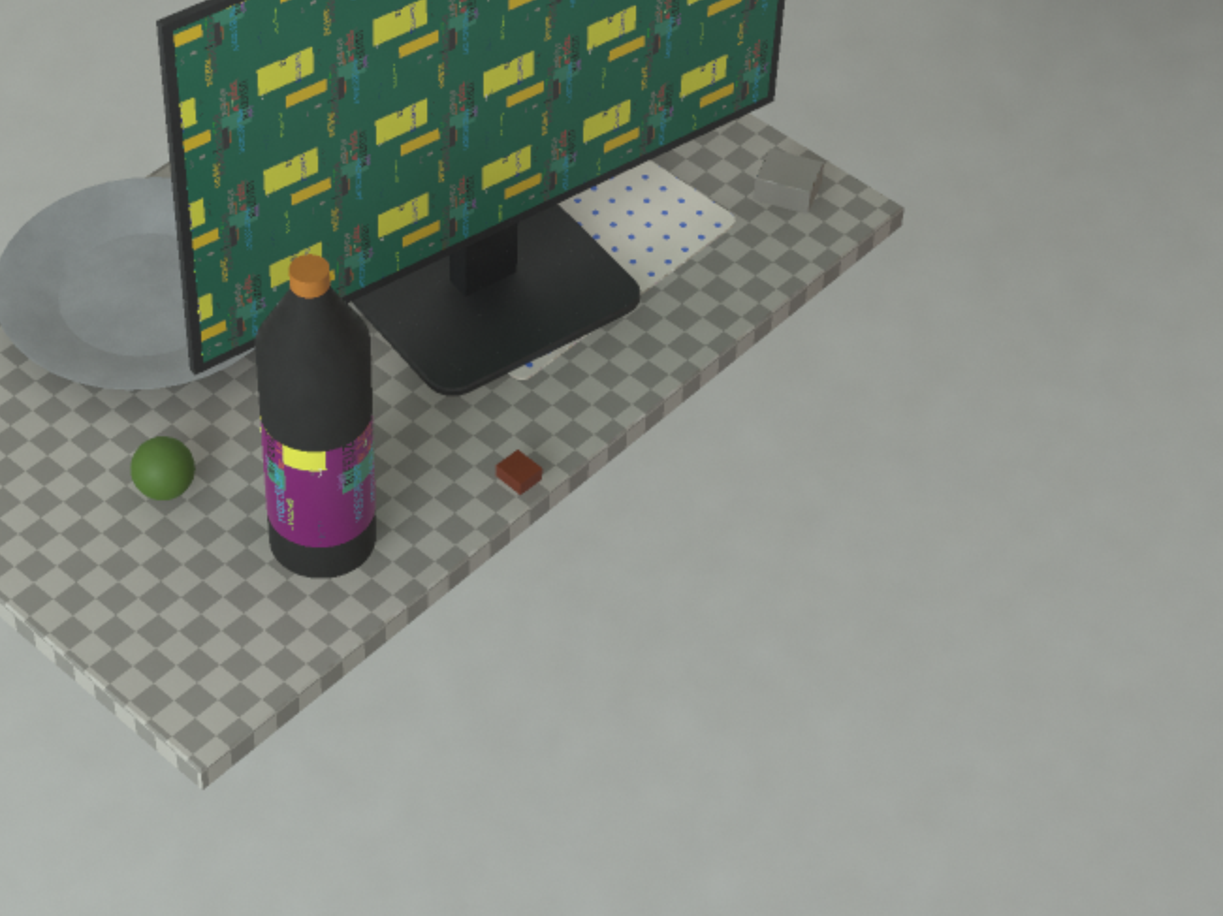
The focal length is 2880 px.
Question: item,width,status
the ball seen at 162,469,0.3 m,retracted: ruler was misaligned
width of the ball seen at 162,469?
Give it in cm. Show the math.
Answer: Depth ≈ 235.3 cm
Endpoints: (140, 490), (184, 446)
Size in the image = sqrt((184 - 140)^2 + (490 - 446)^2) = 62 px
Physical size = depth * size in the image / focal length = 235.3 * 62 / 2880 = 5.1 cm
